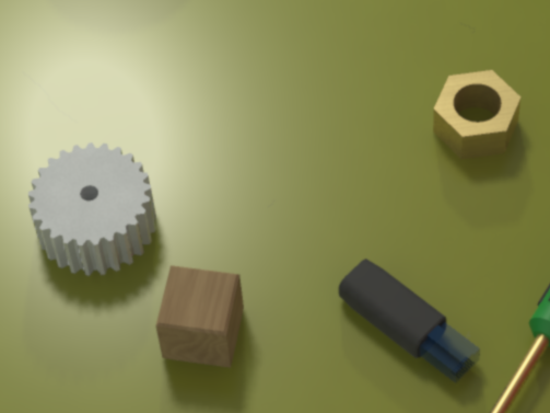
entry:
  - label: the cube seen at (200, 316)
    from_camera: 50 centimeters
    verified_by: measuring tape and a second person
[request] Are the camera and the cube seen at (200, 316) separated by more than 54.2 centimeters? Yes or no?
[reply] No.
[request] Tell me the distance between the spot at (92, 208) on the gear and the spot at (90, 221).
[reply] 0.4 centimeters.
